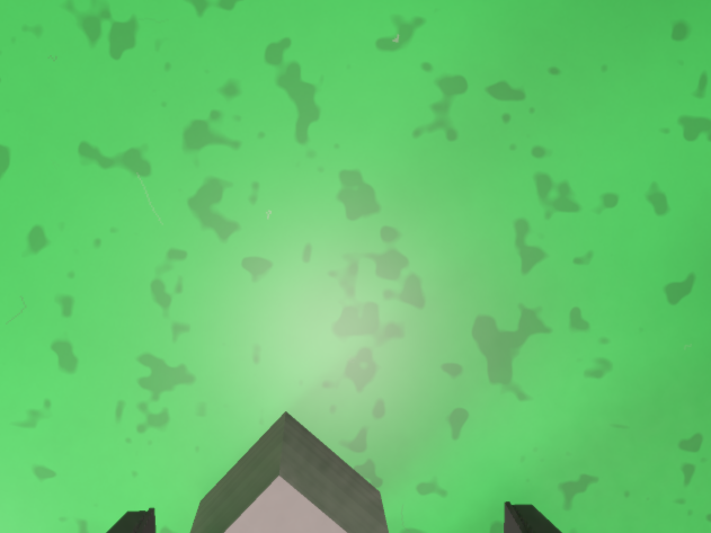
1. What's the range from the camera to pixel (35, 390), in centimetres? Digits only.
14.1
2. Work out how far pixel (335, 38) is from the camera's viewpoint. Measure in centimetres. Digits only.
13.4
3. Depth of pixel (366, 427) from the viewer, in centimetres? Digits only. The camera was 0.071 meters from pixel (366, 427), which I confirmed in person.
7.1
